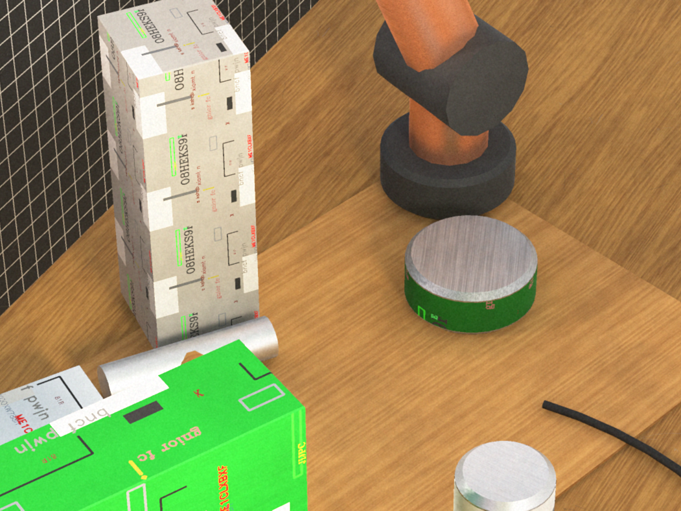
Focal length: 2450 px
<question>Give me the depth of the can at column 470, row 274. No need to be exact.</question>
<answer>The depth is 154 cm.</answer>
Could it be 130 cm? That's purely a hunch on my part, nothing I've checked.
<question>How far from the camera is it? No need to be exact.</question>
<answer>154 cm, roughly.</answer>
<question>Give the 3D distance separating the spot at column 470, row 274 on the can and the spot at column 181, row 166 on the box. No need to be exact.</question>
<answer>Approximately 21 cm.</answer>
